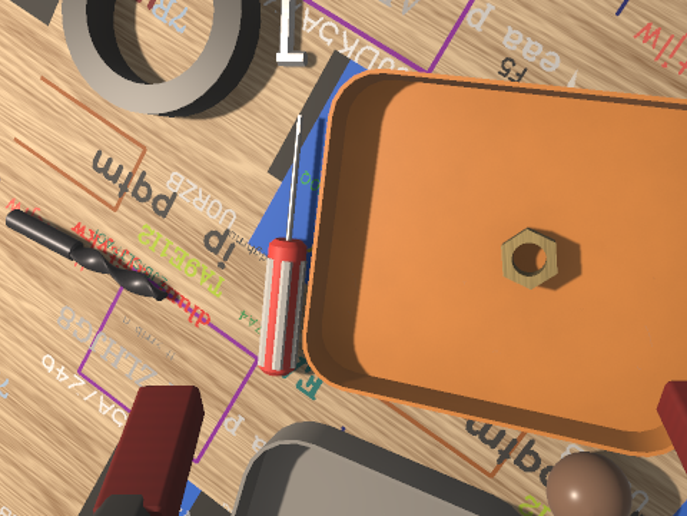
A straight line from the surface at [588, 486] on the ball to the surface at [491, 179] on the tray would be 15 centimetres long.
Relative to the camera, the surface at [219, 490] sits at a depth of 40 centimetres.
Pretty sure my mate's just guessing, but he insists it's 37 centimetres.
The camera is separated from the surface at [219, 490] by 40 centimetres.
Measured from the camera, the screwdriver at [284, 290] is 35 centimetres away.
